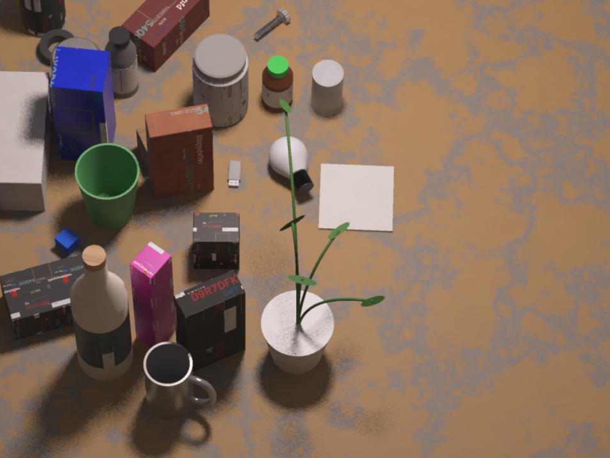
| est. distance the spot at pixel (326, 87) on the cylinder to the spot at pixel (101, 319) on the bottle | 0.53 meters |
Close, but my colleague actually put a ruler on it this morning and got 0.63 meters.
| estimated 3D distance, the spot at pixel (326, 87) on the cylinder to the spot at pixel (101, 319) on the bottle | 0.63 meters |
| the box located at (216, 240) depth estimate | 4.16 meters |
